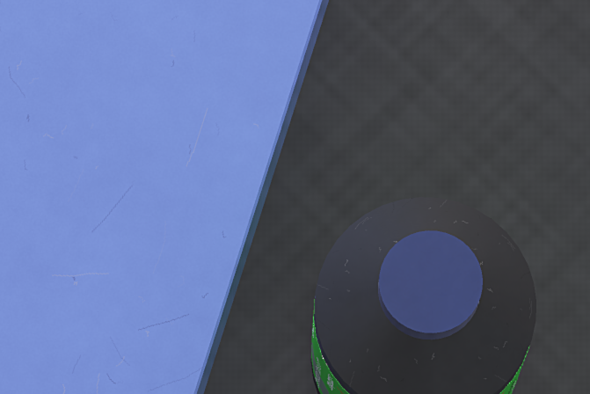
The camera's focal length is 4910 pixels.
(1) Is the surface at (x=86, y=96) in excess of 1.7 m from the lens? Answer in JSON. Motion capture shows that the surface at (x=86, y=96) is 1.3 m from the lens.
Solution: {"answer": false}
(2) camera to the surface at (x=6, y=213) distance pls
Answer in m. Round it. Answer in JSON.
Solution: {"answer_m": 1.3}
